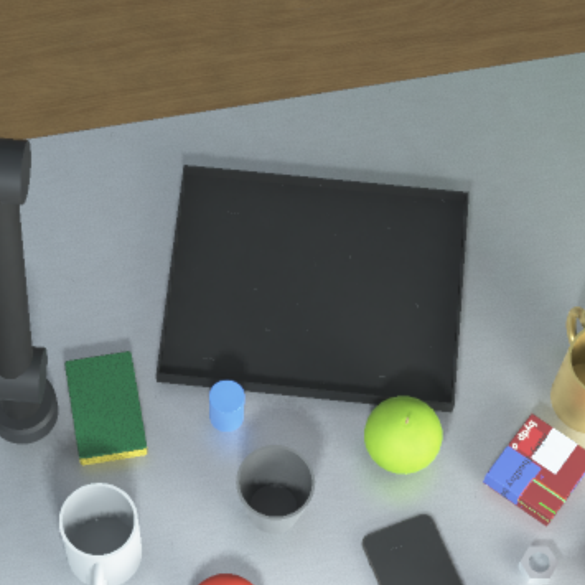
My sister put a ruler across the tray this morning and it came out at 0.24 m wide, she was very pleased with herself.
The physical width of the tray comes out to 0.24 m.
